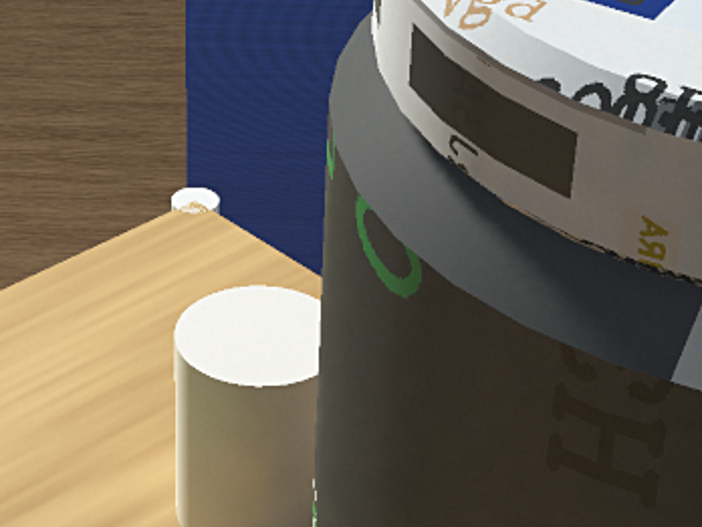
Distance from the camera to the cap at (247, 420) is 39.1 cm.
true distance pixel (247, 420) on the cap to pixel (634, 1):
18.6 cm.
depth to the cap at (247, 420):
39.1 cm.
